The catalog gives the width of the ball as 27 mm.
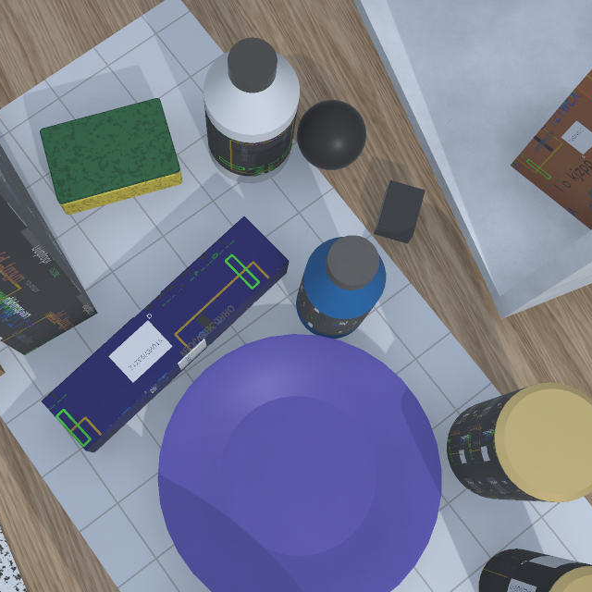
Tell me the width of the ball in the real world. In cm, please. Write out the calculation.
Actual span = 2.7 cm (your figure)
So the width is 2.7 cm.
